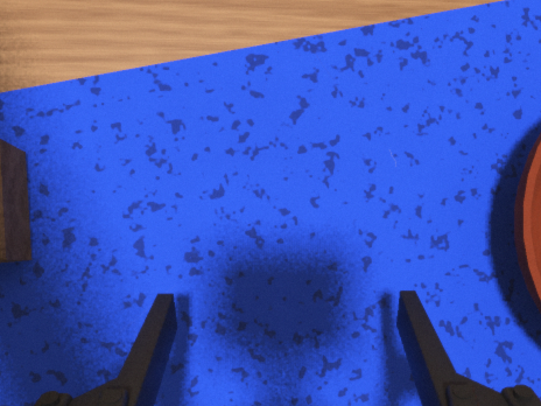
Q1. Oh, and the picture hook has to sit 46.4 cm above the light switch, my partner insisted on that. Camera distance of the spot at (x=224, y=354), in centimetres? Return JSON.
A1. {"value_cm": 21}

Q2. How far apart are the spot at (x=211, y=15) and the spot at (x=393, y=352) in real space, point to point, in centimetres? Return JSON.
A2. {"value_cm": 15.6}

